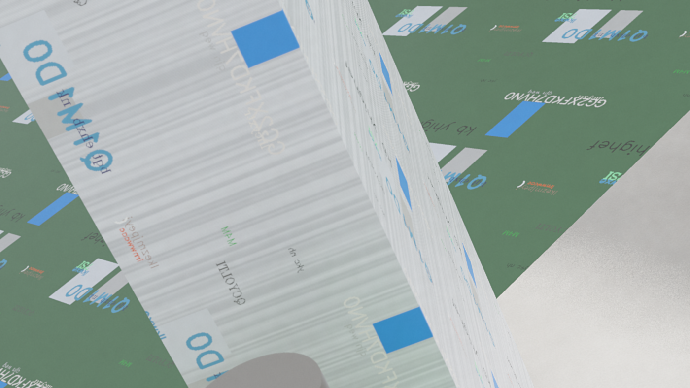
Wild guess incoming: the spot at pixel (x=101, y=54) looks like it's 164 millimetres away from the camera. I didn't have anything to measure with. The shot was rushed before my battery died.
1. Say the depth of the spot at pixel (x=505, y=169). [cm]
Around 200.8 centimetres
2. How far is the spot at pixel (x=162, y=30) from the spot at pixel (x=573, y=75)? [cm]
Around 192.2 centimetres
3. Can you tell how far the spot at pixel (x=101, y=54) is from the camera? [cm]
Around 29.2 centimetres
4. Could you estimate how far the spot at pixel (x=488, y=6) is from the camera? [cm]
Around 252.7 centimetres
